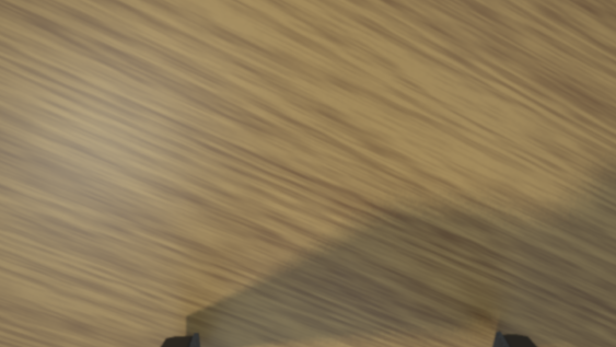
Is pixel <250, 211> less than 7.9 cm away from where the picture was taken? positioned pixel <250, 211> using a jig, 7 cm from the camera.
Yes
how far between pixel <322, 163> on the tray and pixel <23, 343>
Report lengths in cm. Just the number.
6.2
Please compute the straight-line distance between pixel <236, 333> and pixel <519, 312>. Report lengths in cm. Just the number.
5.1
